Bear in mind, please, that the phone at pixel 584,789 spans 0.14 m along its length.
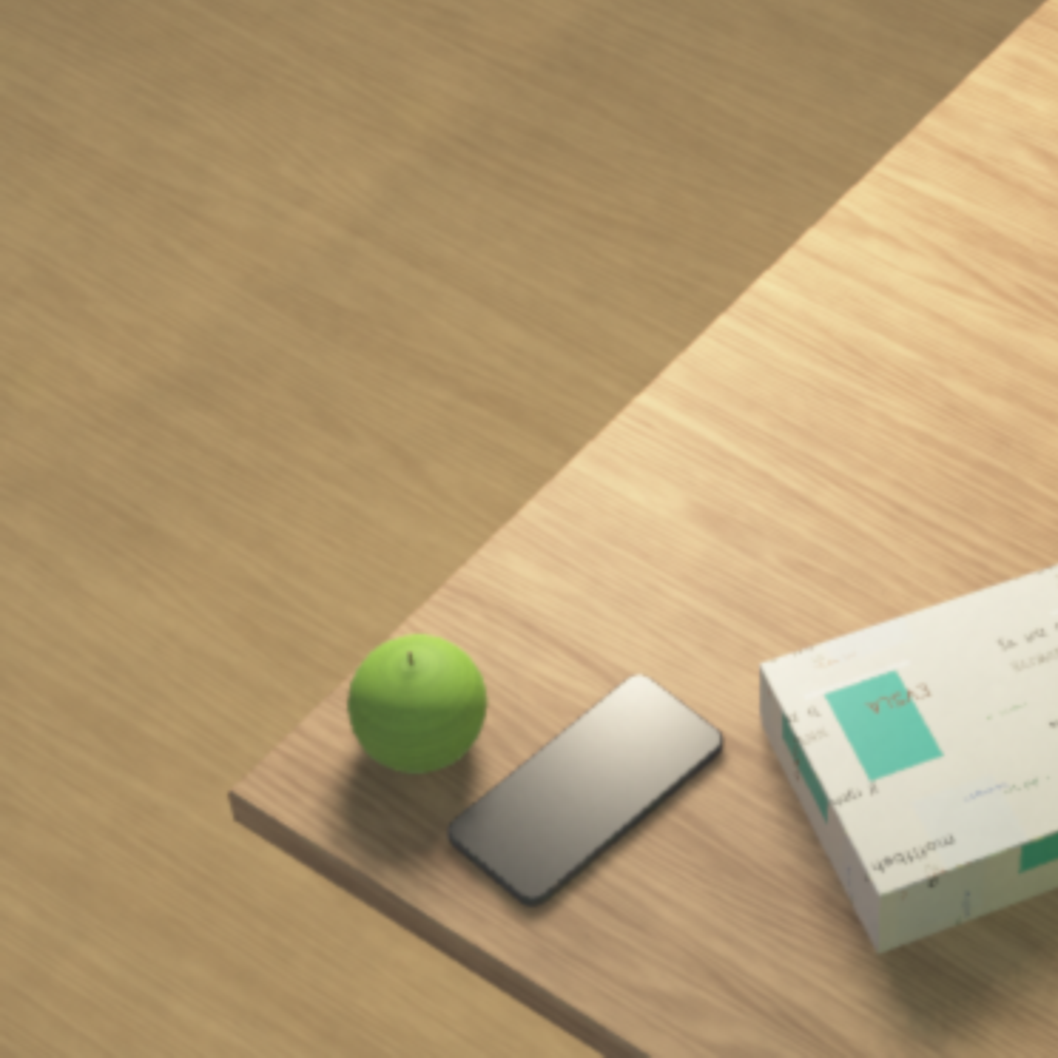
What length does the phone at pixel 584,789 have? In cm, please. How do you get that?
Real span = 14.0 cm (your figure)
There's nothing to calculate: the length is 14.0 cm.
